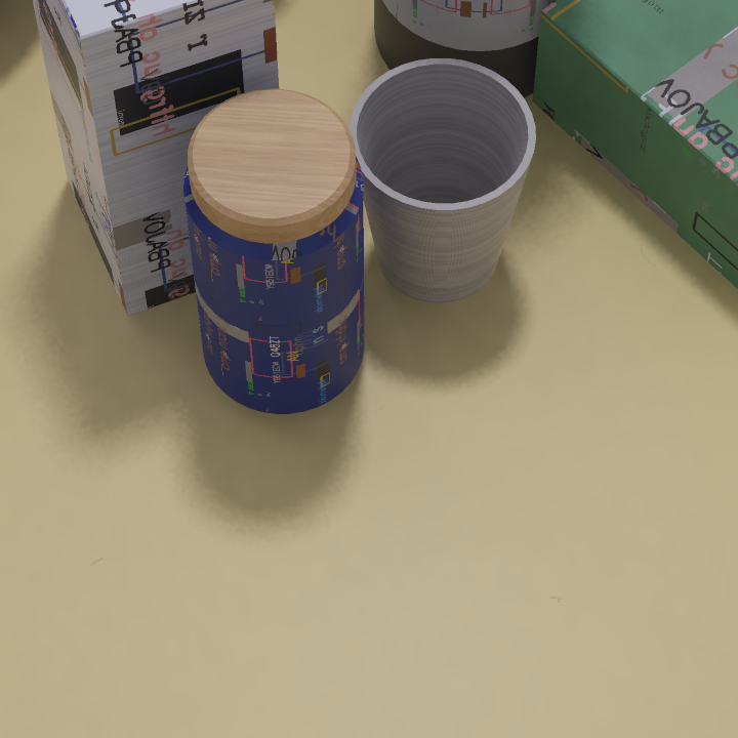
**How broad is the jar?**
~6 cm.

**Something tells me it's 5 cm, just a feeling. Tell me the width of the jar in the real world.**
~6 cm.

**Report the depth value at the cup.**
~98 cm.

